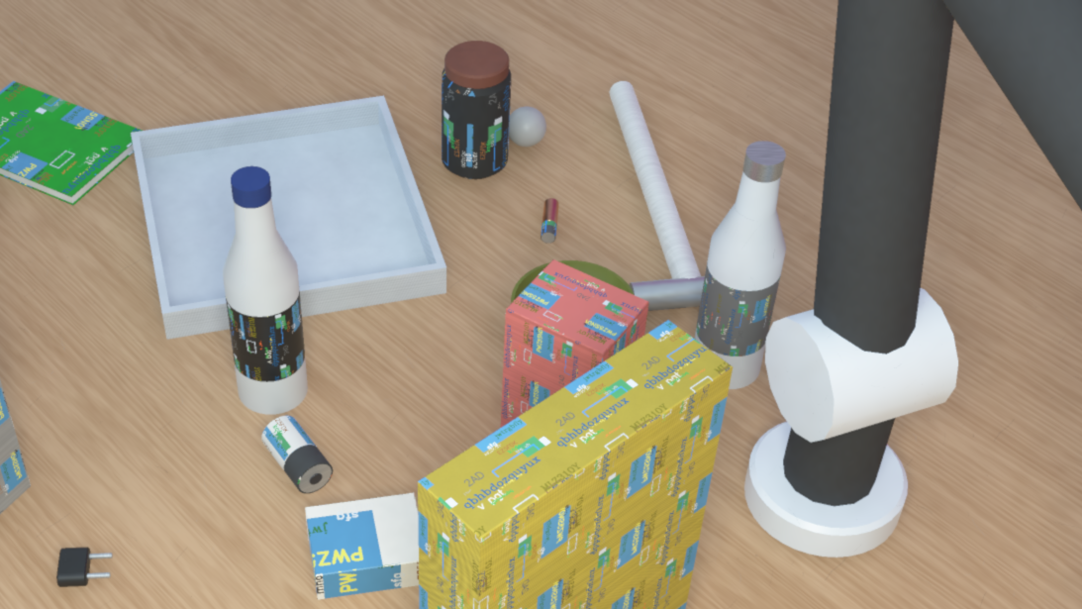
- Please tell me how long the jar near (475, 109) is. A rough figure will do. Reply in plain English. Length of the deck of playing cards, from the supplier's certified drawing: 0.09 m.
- I'd say 0.13 m.
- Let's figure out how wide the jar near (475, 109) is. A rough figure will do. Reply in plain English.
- Probably around 0.06 m.
